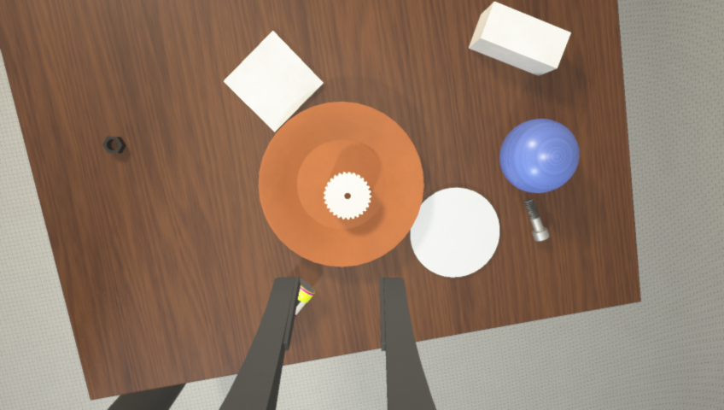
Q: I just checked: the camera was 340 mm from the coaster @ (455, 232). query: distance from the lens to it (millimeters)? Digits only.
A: 340
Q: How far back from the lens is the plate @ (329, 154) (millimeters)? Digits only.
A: 327
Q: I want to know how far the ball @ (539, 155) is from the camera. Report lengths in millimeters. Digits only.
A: 286
